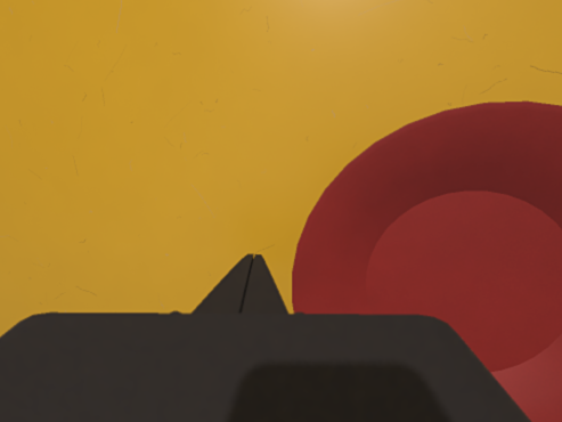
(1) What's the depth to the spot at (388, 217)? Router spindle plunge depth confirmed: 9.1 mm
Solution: ~136 mm
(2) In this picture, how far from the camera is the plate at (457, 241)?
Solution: ~134 mm
